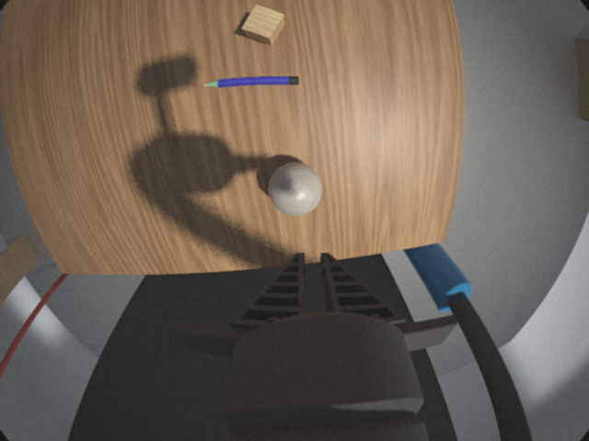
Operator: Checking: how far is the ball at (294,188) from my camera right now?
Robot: The camera is 207 millimetres from the ball at (294,188).
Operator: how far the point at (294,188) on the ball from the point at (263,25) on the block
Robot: Somewhere around 163 millimetres.
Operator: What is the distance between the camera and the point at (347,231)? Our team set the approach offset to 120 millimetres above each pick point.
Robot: Estimated at 298 millimetres.
